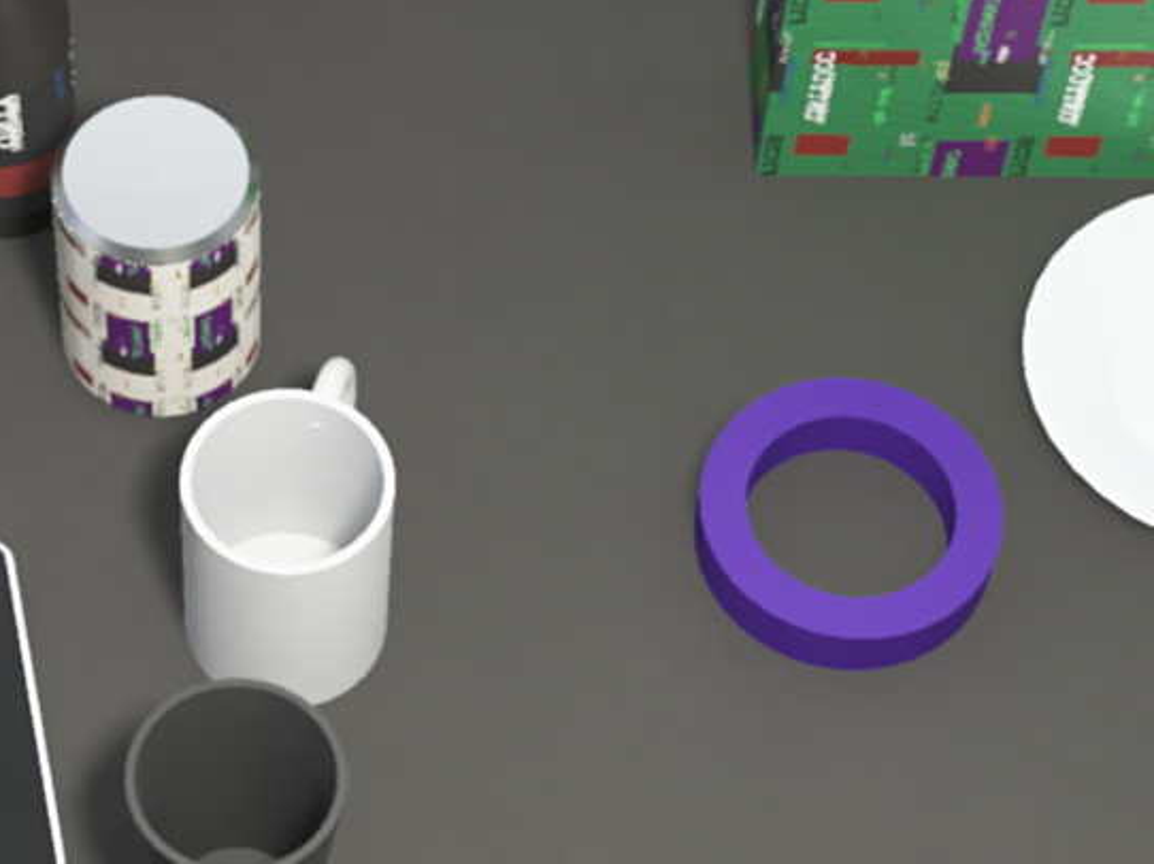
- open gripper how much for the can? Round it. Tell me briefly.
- The true width of the can is 7 centimetres.
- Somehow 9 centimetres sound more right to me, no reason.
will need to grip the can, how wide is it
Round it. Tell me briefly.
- The can has a width of 7 centimetres.
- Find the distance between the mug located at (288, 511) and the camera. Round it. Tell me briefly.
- The camera sees the mug located at (288, 511) at a depth of 144 centimetres.
